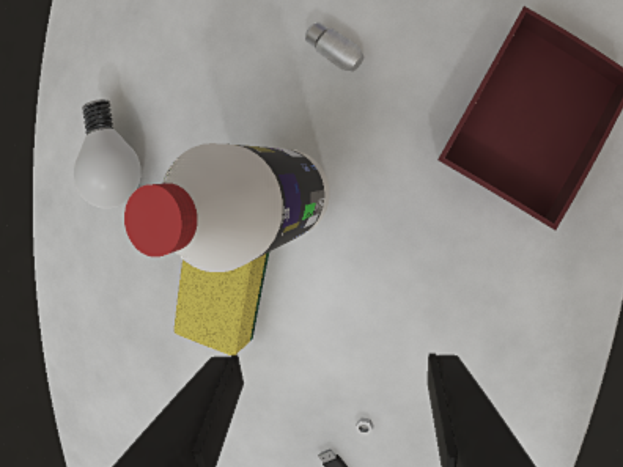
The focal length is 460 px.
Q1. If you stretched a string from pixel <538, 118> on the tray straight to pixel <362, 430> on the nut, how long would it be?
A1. 28 cm.

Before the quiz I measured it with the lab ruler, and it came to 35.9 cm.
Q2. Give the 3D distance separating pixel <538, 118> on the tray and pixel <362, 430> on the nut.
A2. 35.9 cm.

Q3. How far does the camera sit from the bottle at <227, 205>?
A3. 26.5 cm.

